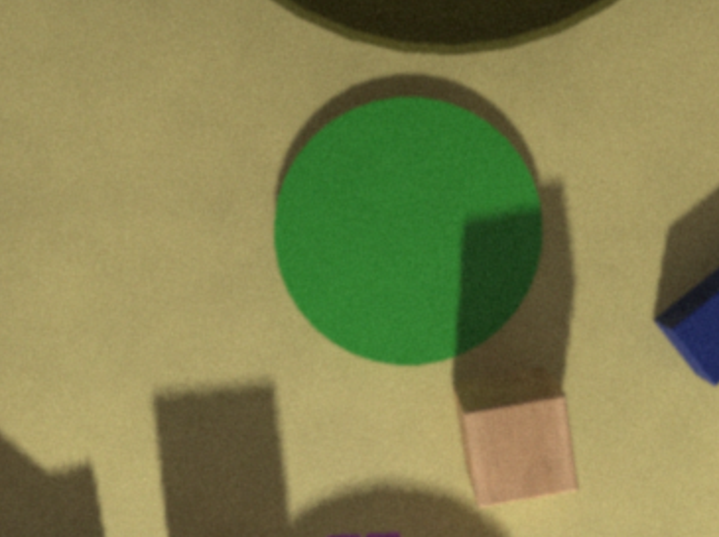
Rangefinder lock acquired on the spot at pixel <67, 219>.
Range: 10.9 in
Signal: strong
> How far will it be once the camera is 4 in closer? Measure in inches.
6.9
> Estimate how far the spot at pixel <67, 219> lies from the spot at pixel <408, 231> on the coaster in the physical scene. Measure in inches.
4.8
